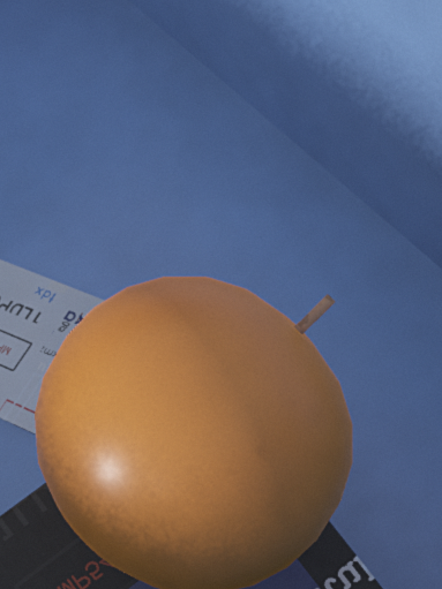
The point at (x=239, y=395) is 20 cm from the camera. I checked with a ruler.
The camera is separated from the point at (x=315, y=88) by 33.4 cm.
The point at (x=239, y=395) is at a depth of 20 cm.
